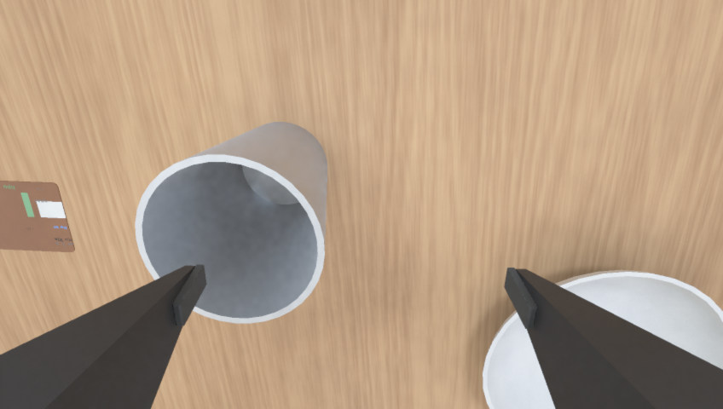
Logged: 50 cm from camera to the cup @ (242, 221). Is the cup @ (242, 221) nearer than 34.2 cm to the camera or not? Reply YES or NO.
NO

